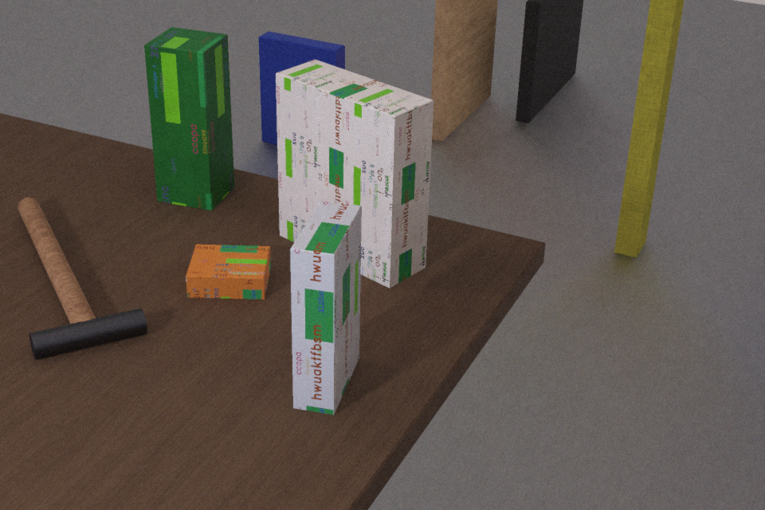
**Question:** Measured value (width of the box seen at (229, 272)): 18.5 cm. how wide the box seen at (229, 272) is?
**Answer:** 18.5 cm wide.

